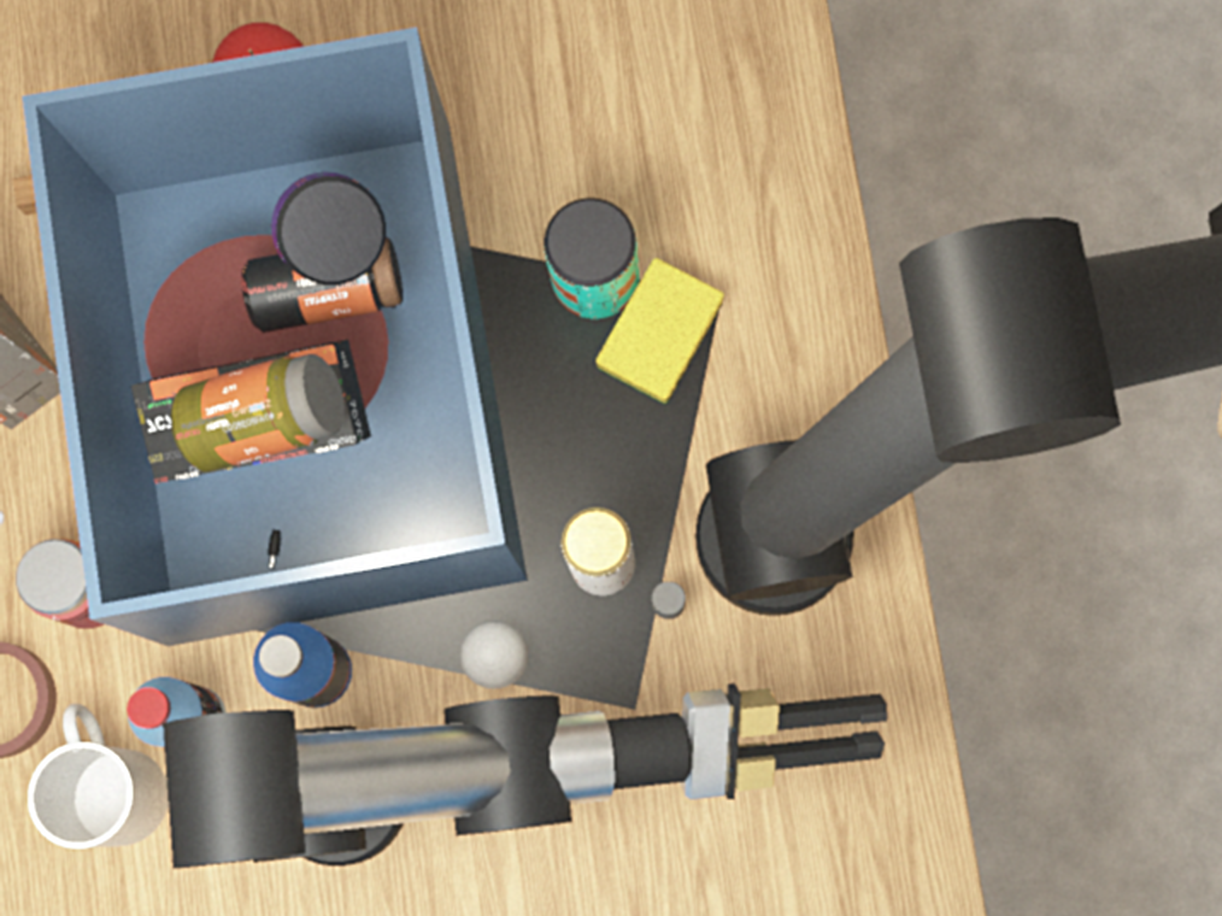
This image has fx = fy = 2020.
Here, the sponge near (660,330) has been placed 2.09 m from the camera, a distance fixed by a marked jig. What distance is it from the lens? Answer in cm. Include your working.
Depth ≈ 209.0 cm (given)
There's nothing to calculate: the depth is 209.0 cm.
